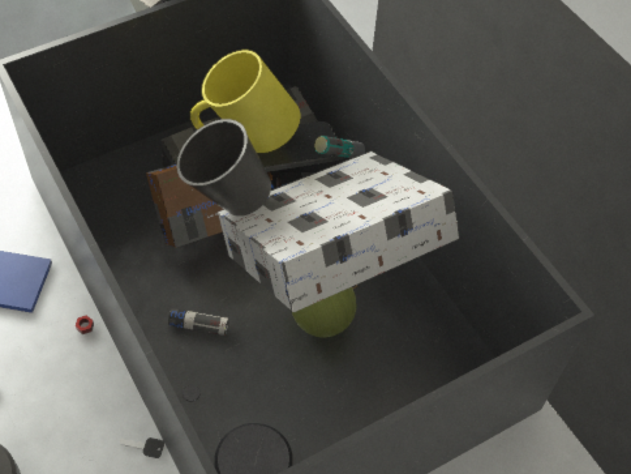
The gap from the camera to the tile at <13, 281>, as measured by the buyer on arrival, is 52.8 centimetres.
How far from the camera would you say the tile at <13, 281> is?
52.8 centimetres
